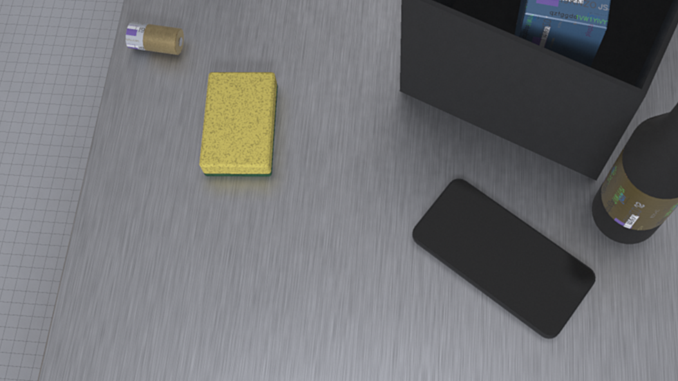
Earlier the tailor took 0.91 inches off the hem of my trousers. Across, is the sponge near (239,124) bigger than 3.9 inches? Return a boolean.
false
